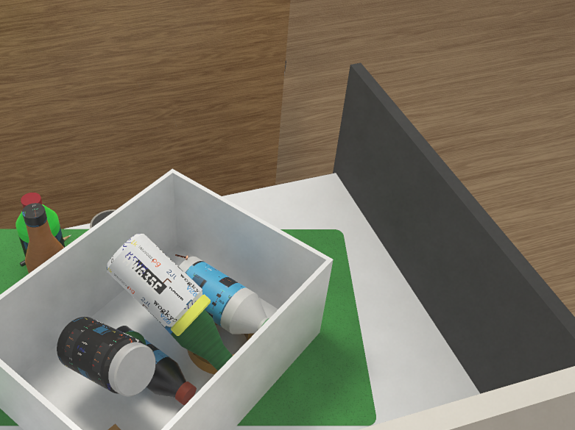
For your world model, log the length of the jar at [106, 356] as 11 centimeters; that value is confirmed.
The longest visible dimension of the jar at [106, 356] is 11 centimeters.
